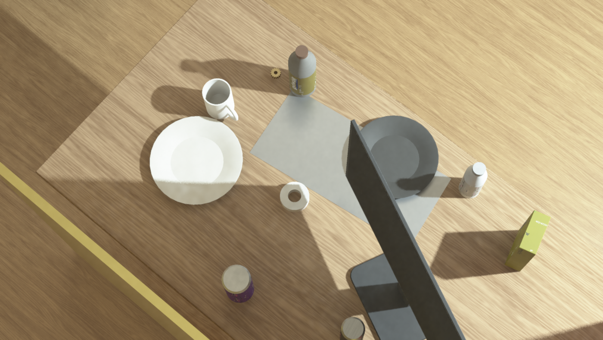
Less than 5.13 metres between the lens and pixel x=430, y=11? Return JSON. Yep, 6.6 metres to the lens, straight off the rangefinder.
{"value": false}
